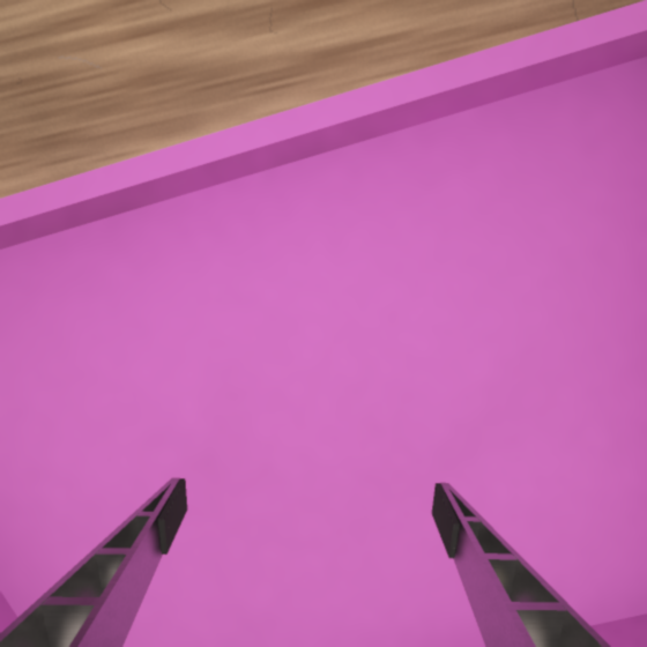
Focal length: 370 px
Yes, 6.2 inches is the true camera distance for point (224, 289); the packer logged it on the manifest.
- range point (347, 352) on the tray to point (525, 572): 3.9 inches.
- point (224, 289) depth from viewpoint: 6.2 inches.
